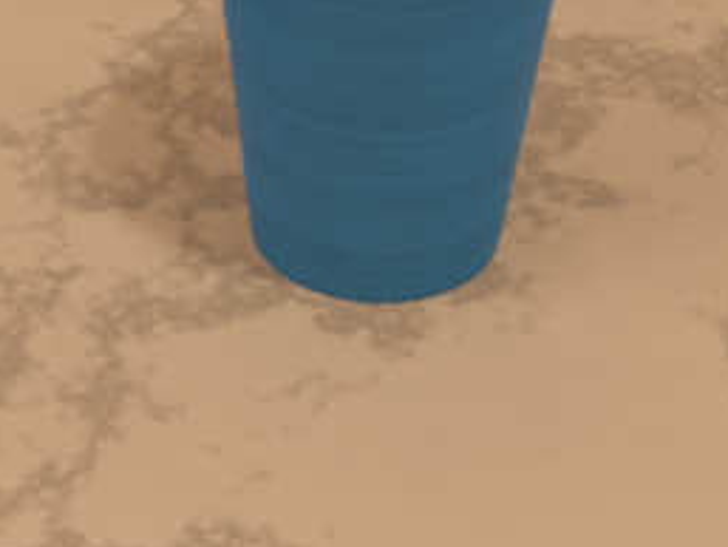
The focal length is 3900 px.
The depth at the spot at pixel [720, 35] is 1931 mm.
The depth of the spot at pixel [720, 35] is 1931 mm.
